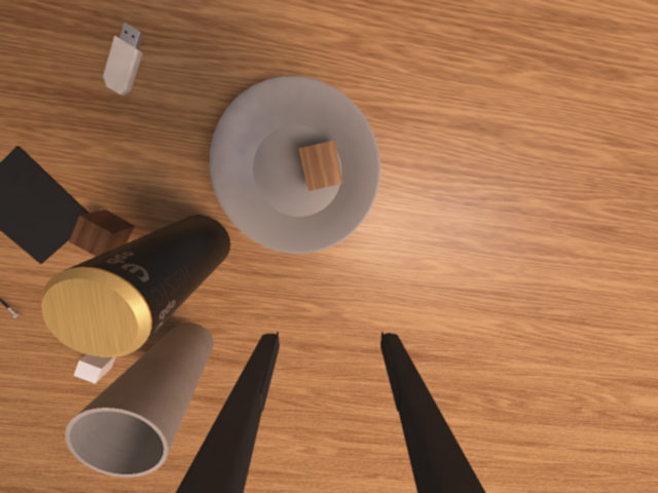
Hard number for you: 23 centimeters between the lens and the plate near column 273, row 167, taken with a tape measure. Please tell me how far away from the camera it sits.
23 centimeters
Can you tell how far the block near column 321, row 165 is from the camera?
around 21 centimeters
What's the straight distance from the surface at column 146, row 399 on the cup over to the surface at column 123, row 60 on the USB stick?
around 25 centimeters
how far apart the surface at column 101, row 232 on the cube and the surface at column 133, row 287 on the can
around 14 centimeters
